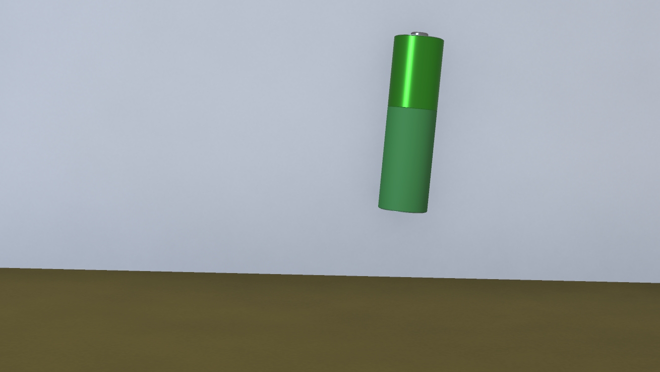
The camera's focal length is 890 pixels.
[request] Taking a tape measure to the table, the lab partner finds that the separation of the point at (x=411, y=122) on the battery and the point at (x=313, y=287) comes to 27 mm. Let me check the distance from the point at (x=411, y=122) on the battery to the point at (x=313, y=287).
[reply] 27 mm
